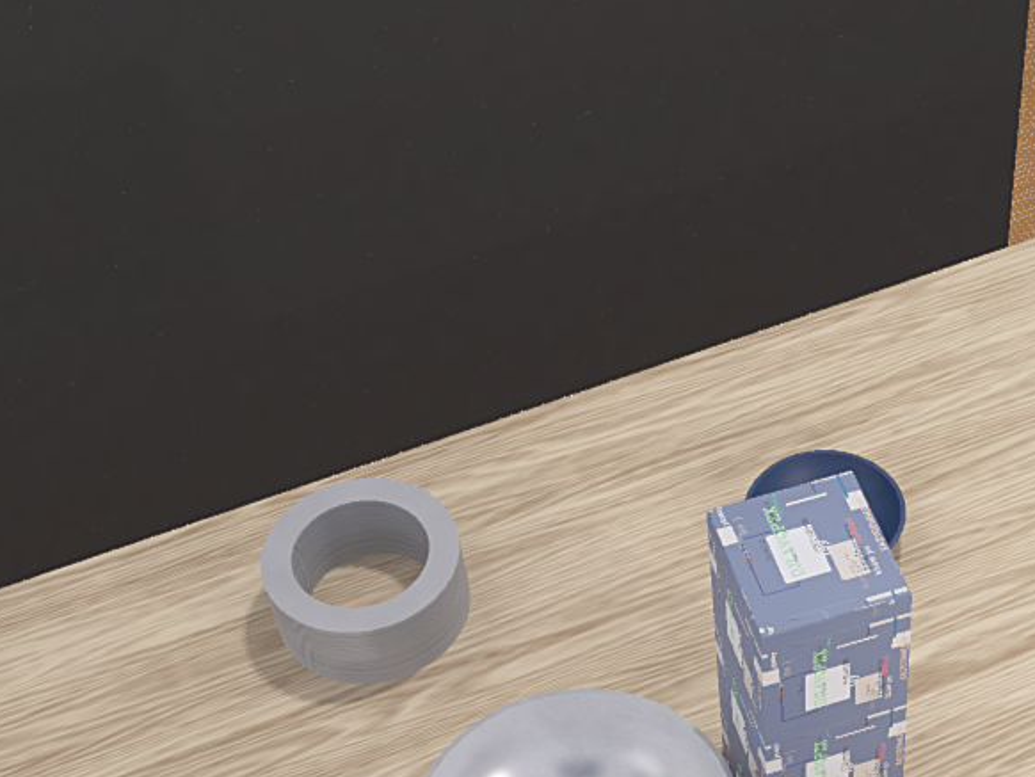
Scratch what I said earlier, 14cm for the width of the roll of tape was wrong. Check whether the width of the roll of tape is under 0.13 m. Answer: Yes
